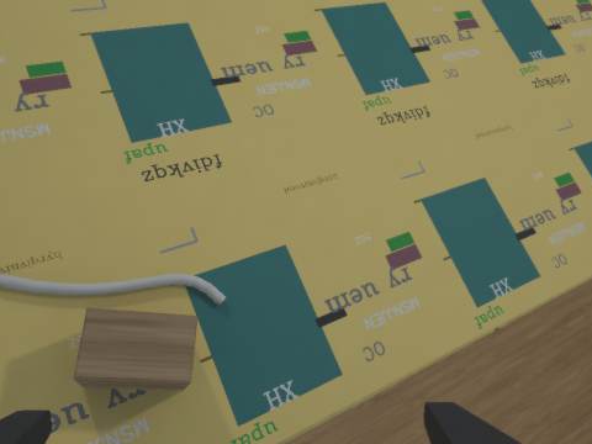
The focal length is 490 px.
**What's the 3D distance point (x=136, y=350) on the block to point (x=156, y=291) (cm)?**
5.4 centimetres

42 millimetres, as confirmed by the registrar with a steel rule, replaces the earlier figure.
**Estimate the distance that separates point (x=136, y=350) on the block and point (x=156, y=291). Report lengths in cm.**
4.2 centimetres

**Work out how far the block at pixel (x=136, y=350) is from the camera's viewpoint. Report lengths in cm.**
15.1 centimetres

